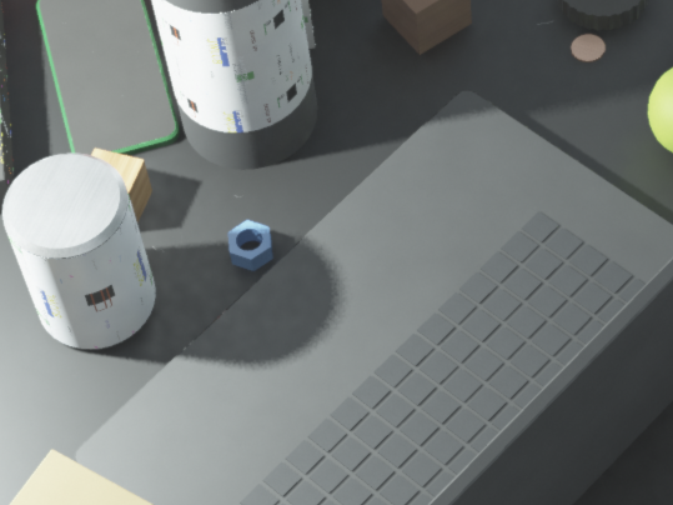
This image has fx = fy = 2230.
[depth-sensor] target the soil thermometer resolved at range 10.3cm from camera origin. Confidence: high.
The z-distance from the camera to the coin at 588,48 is 145.4cm.
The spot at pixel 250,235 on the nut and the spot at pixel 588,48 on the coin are 25.5cm apart.
